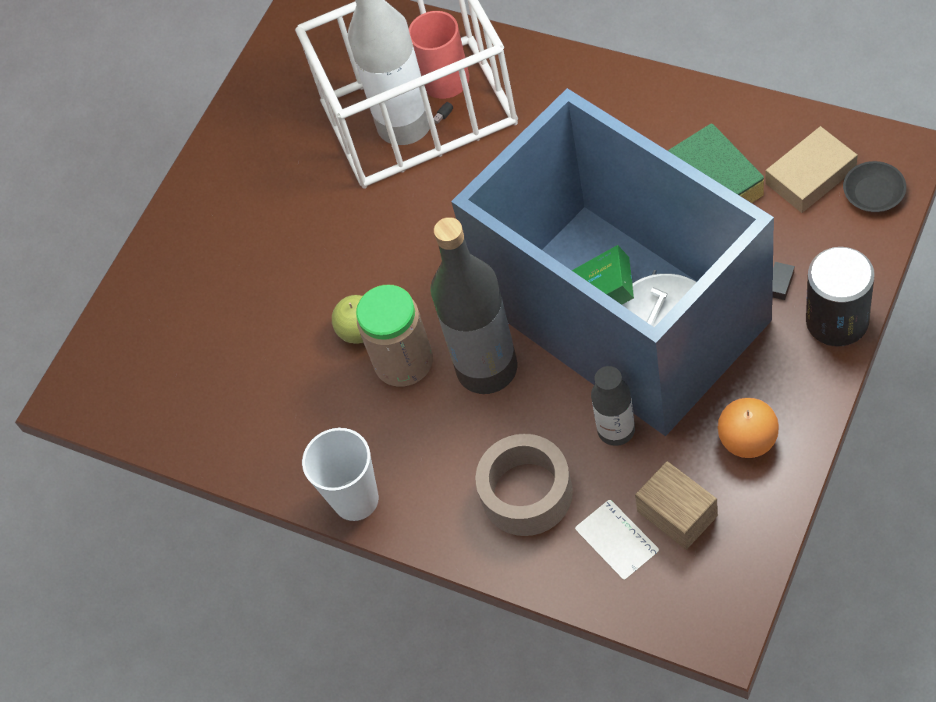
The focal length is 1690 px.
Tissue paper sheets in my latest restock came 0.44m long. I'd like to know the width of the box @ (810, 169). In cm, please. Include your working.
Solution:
Distance ~ 209.9 cm
Edge pixels: (794, 147), (829, 190)
Size in the image = sqrt((829 - 794)**2 + (190 - 147)**2) = 55 px
Physical size = distance * size in the image / focal length = 209.9 * 55 / 1690 = 6.8 cm
